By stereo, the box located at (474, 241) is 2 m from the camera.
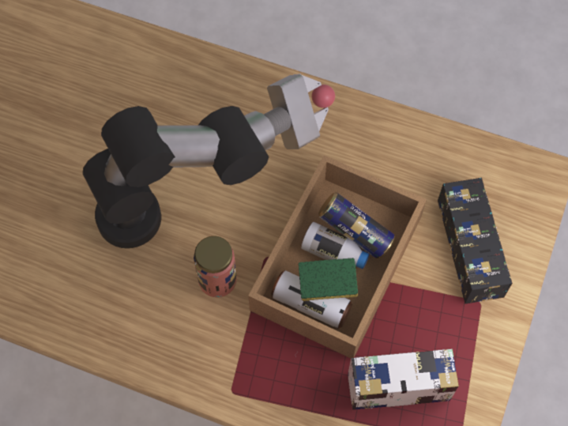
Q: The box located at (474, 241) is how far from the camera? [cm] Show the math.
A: Distance from the camera ≈ 200.0 cm (your figure)
No estimate is needed, so the answer is 200.0 cm.
